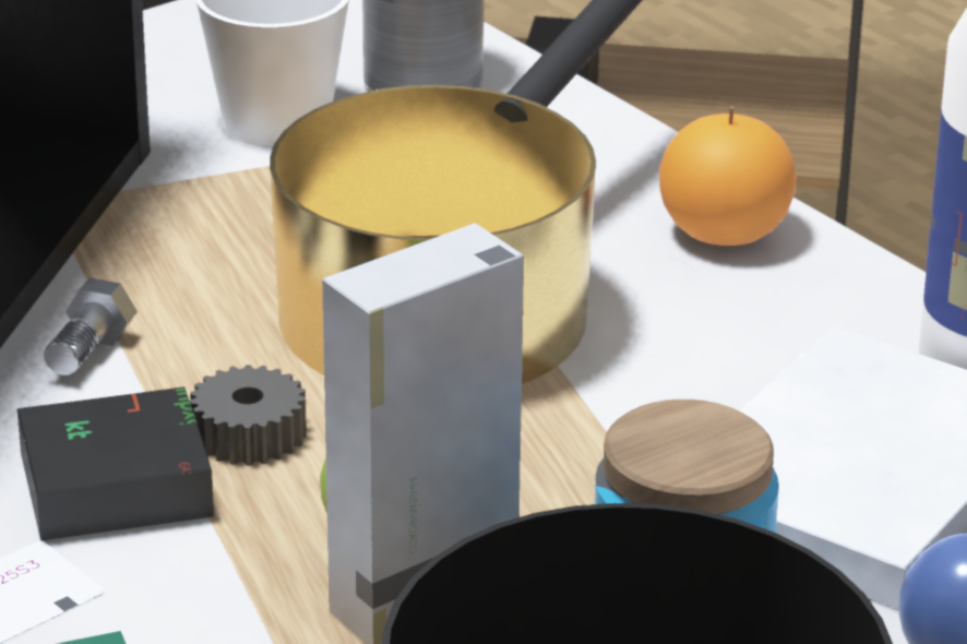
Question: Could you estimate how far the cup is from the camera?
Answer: 5.7 feet

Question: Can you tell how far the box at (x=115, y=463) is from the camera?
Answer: 4.7 feet

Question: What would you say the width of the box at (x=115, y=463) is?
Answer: 0.3 feet

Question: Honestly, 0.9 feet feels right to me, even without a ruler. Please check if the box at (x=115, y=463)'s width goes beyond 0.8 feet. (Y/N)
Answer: N

